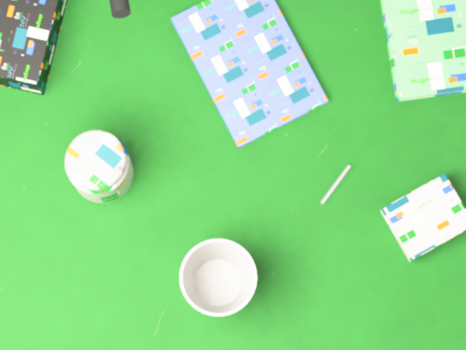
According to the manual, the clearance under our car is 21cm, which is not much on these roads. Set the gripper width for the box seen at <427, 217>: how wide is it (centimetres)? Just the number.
9
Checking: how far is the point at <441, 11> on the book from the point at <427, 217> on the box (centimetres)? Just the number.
25
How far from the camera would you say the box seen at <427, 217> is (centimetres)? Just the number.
177
